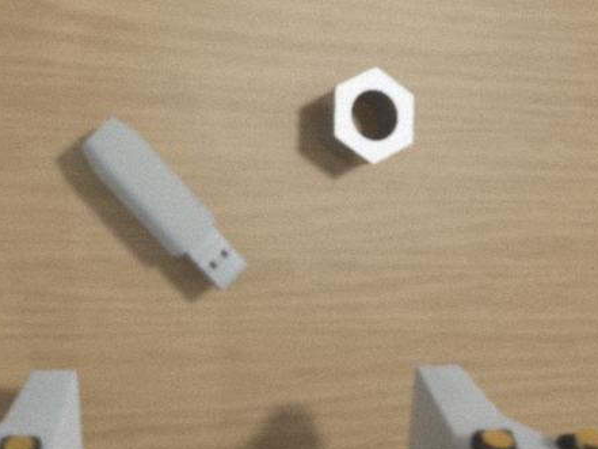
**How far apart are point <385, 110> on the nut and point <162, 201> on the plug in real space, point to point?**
61 mm.

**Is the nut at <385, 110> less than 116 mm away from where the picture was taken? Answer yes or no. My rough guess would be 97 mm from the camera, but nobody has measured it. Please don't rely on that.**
No.

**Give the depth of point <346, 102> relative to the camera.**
171 mm.

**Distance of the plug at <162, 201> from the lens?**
152 mm.

